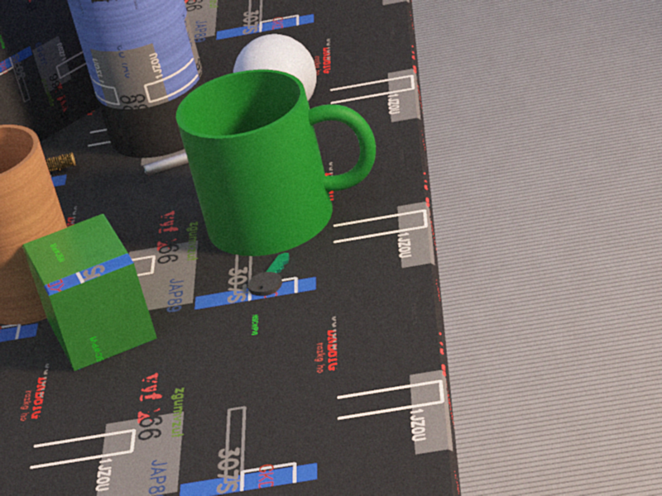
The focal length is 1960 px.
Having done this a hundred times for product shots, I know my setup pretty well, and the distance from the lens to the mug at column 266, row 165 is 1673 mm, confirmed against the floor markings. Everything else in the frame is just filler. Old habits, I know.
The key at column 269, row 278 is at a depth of 1682 mm.
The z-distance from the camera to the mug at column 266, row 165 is 1673 mm.
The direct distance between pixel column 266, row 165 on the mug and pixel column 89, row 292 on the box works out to 191 mm.
